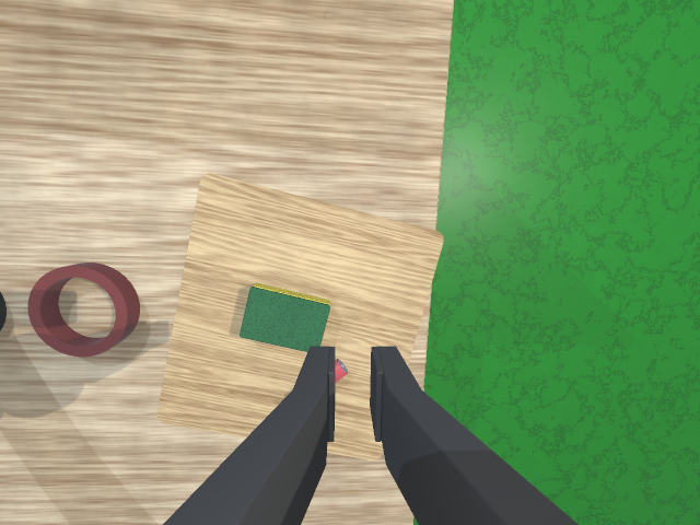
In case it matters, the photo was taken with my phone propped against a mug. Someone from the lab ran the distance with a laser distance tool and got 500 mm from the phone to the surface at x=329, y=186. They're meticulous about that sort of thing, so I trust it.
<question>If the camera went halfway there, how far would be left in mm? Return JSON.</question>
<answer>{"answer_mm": 250}</answer>
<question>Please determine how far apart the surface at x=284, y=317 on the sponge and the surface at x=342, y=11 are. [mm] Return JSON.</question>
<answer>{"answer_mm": 447}</answer>
